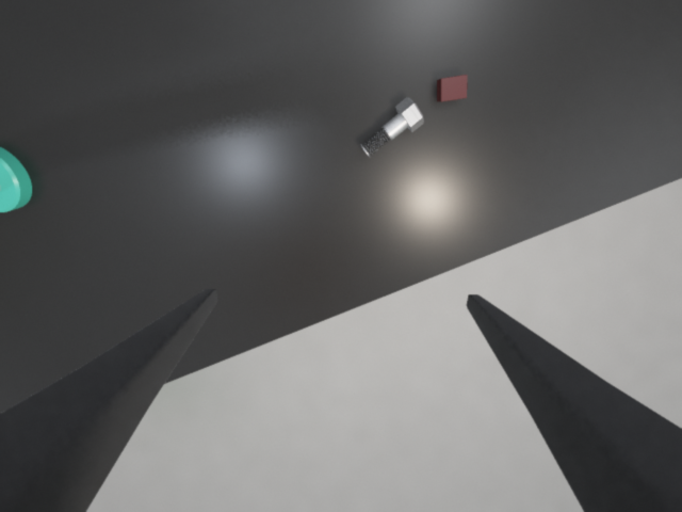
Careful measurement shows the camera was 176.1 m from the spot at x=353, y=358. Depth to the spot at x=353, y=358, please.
I think there's been a mix-up: it looks like 176.1 cm, not 176.1 m.
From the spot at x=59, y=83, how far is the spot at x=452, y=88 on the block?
46.3 cm
